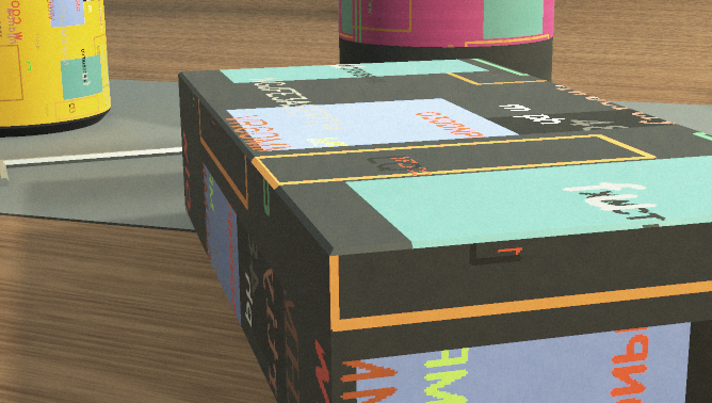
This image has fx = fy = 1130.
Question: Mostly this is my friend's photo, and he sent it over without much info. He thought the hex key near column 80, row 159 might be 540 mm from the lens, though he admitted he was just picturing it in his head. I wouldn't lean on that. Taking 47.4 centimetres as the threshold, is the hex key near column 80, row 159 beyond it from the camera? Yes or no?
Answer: No.

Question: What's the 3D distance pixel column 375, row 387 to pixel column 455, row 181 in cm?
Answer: ~4.3 centimetres.

